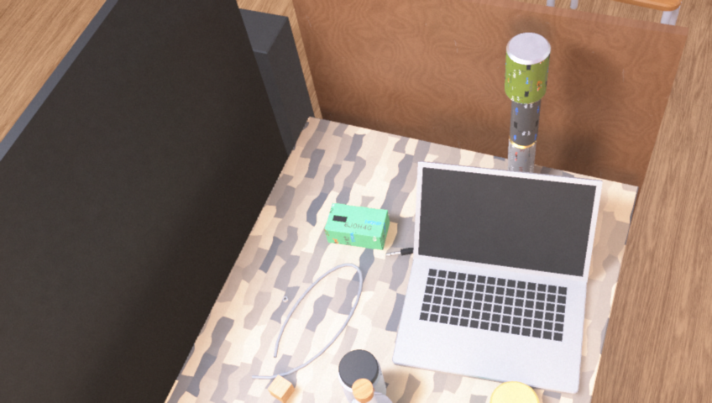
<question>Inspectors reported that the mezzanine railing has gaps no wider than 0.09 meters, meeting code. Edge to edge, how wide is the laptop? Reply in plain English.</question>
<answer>The laptop: about 0.33 meters.</answer>
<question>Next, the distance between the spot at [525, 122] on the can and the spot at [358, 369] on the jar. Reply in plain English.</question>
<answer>Estimated: 0.55 meters.</answer>
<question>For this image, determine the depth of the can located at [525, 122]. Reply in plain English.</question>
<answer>The can located at [525, 122] sits about 1.46 meters away.</answer>
